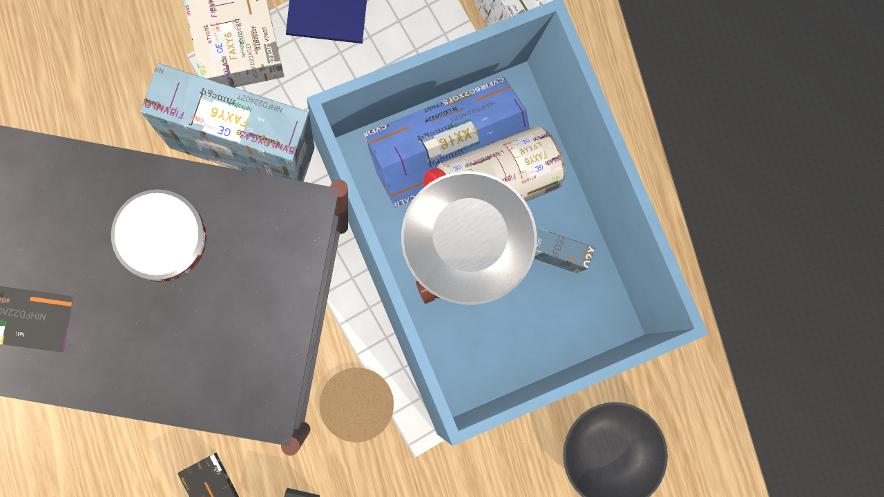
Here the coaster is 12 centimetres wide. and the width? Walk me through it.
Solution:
True span ≈ 12.0 cm (given)
No estimate is needed, so the answer is 12.0 cm.
